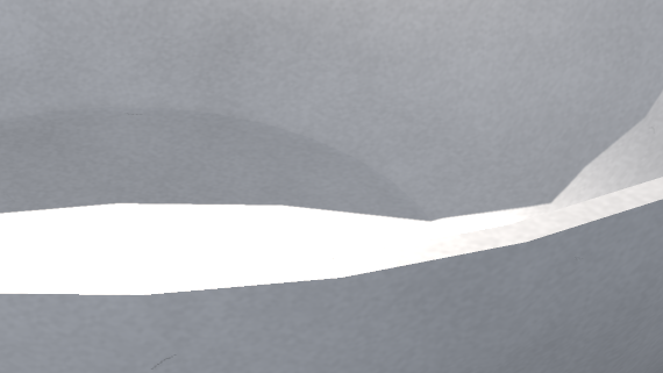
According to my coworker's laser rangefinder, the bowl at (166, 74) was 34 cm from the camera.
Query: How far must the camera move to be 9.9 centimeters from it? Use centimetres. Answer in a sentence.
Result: That would be 24.1 centimeters.
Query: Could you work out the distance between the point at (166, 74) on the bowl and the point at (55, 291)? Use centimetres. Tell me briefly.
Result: 12 centimeters
